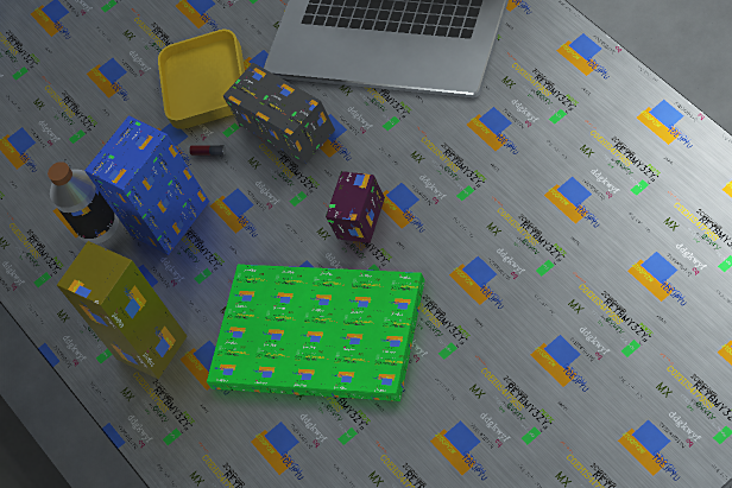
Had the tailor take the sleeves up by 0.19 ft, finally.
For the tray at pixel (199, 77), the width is 0.4 ft.
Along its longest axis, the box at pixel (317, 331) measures 0.9 ft.
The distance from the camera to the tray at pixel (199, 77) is 9.2 ft.
